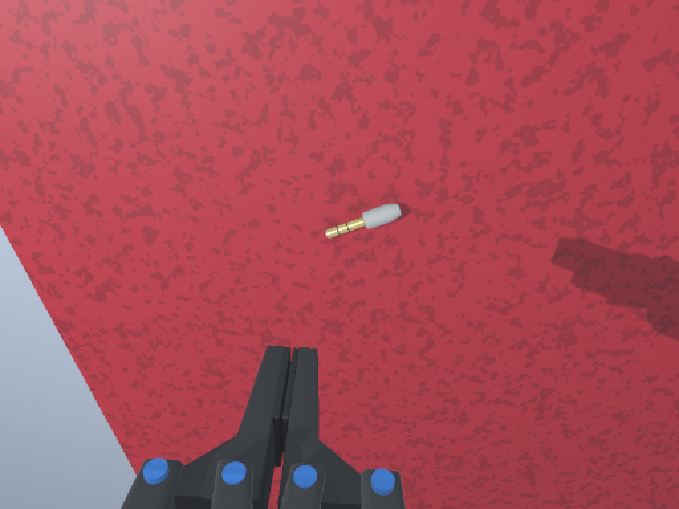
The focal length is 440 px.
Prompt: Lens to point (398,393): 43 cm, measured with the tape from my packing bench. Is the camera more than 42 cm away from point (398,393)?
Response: yes

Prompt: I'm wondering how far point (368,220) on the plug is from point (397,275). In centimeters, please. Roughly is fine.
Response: I get 6 cm.

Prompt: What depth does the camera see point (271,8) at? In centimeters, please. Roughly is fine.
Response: 27 cm from the camera.

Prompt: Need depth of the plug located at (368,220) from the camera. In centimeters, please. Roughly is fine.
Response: The camera is 32 cm from the plug located at (368,220).

